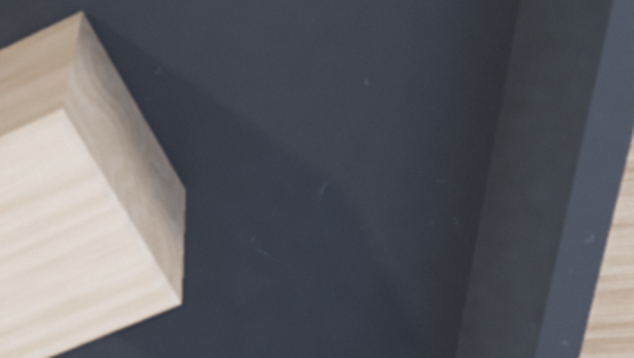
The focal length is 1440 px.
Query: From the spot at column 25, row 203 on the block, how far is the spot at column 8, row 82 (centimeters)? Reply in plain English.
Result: ~2 cm
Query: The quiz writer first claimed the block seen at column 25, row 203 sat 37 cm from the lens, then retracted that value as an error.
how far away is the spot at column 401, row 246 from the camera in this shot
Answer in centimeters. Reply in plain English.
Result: About 22.1 cm from the camera.
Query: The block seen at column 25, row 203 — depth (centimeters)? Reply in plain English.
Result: Somewhere near 17.7 cm.
